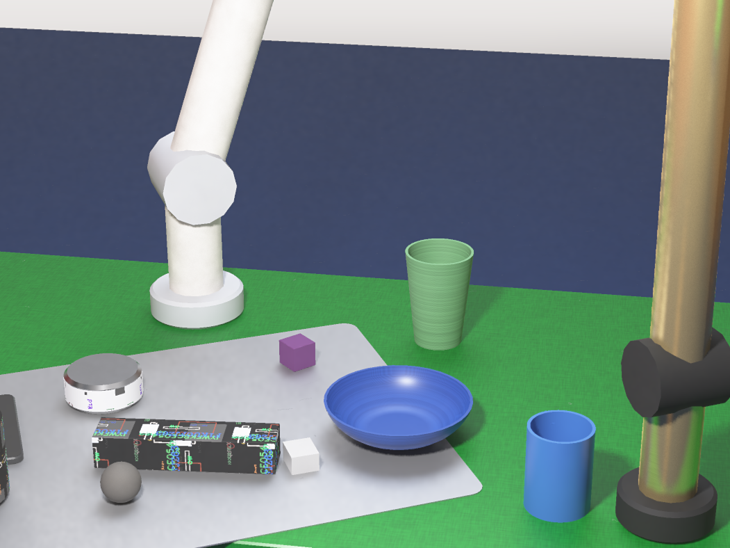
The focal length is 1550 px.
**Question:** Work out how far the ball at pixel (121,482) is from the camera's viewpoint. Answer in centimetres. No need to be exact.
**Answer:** 150

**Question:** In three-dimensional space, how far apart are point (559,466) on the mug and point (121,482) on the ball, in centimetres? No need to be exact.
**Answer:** 42

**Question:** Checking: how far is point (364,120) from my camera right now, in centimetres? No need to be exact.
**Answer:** 524

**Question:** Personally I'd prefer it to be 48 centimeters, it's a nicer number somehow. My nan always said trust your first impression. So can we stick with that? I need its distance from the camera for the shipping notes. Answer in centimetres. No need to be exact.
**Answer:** 524

